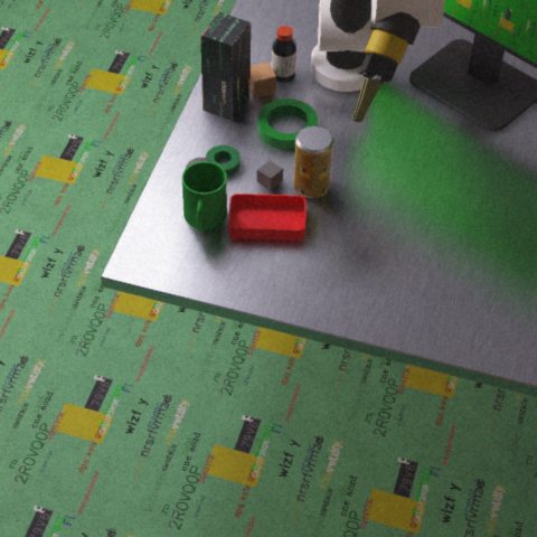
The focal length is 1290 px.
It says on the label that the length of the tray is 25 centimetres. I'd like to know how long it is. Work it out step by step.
Real span = 25.0 cm, as given
So the length is 25.0 cm.
